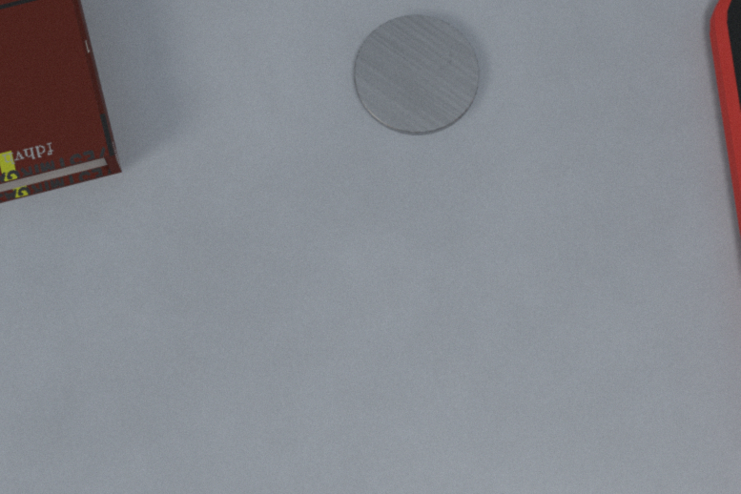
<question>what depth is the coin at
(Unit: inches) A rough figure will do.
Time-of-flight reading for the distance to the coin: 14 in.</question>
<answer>14</answer>
